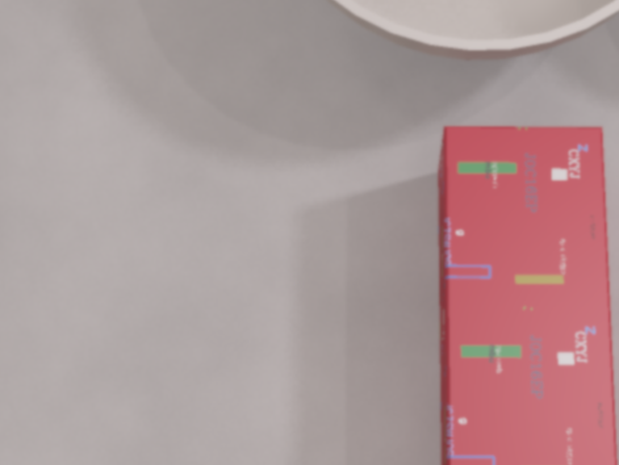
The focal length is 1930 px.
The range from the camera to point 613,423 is 519 millimetres.
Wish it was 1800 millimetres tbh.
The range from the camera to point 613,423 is 519 millimetres.
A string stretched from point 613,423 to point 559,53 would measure 132 millimetres.
